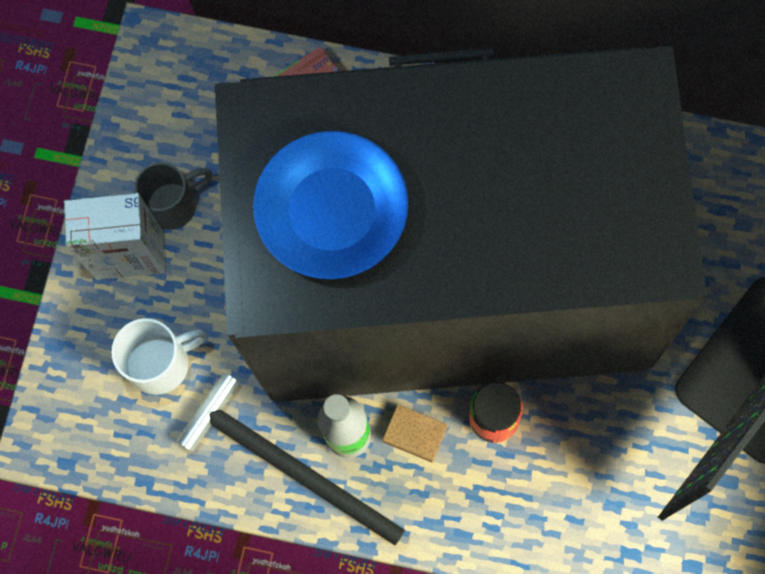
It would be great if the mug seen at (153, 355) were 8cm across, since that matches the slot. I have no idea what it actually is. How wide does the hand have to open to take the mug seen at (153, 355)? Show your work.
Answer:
Depth: about 190.2 cm
Edge pixels: (112, 347), (187, 365)
Apparent span = sqrt((187 - 112)^2 + (365 - 347)^2) = 77 px
Focal length: about 1440 px
Real span = depth * apparent span / focal length = 190.2 * 77 / 1440 = 10.2 cm
